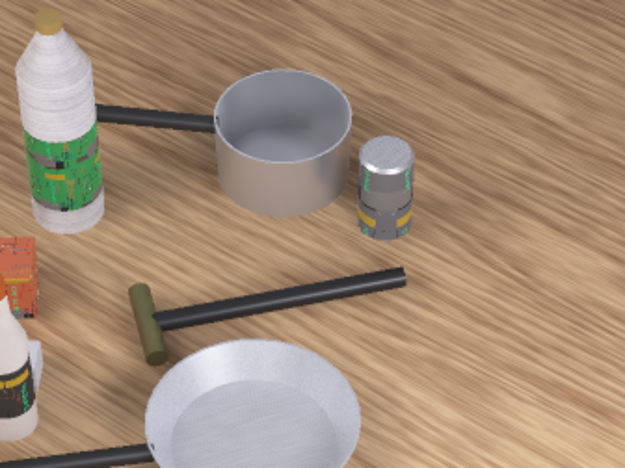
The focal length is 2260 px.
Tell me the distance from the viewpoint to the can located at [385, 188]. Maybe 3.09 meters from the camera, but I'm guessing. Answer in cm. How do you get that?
Actual size ≈ 6.2 cm
Opposite edges: (360, 187), (412, 189)
Size in pixels = √((412 − 360)² + (189 − 187)²) = 52 px
Distance from the camera = focal length × actual size / size in pixels = 2260 × 6.2 / 52 = 269.5 cm
